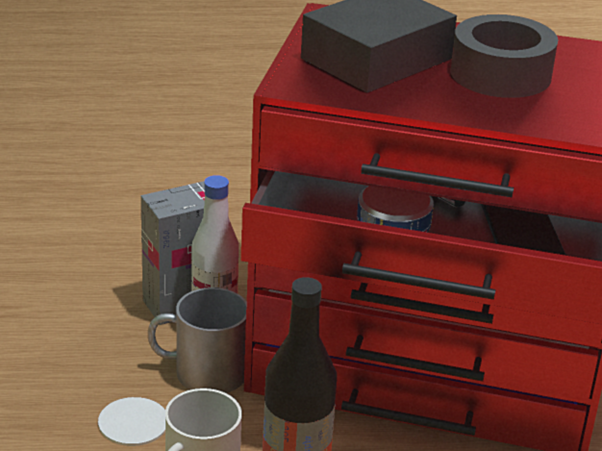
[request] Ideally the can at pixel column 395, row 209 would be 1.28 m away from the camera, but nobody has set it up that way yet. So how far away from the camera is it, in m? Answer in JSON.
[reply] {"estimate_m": 1.55}
